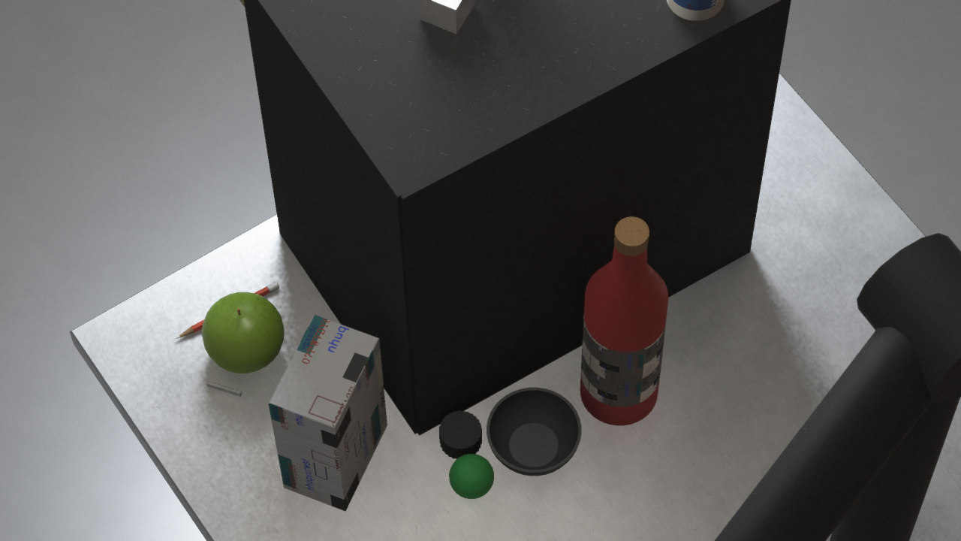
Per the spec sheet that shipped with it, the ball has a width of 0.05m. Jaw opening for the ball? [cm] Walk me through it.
Actual span = 5.0 cm (as stated)
No estimate is needed, so the answer is 5.0 cm.
